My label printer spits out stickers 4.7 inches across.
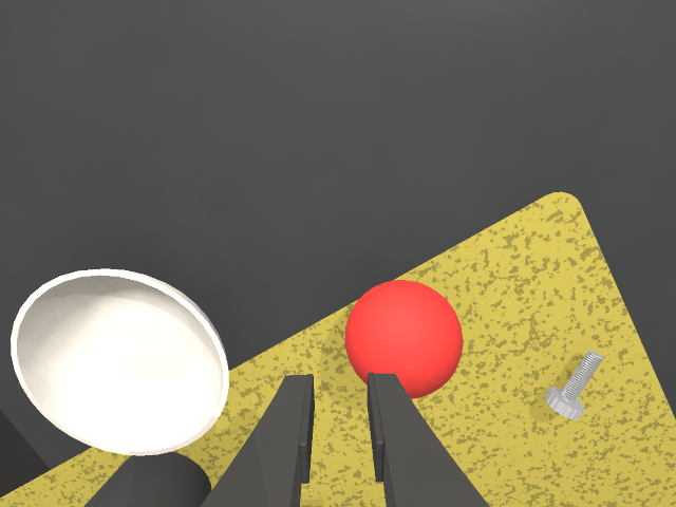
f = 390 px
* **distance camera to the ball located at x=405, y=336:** 6.5 inches
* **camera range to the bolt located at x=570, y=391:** 8.6 inches
